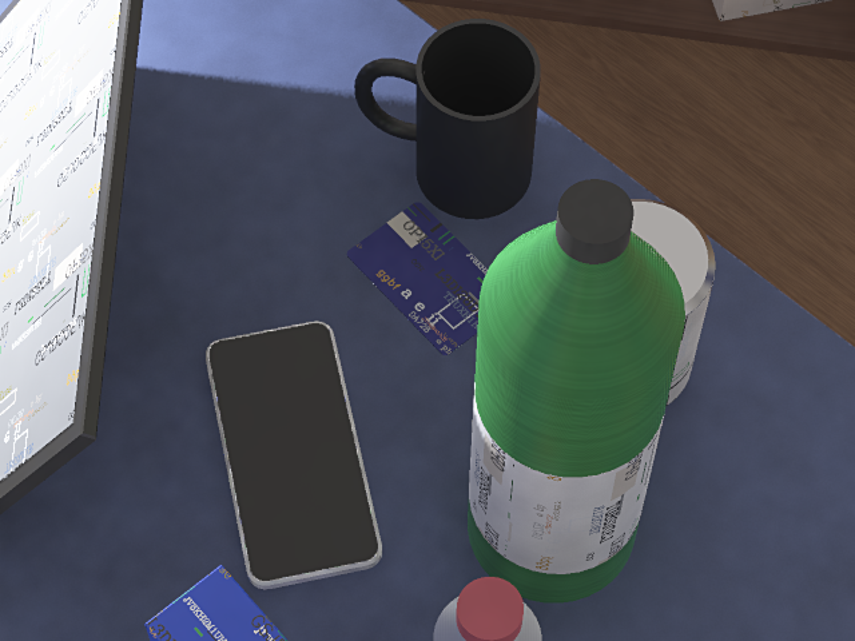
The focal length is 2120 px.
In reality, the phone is 2.7 inches wide.
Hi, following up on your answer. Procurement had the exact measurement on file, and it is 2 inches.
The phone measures 2 inches across.
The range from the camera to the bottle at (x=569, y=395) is 25.4 inches.
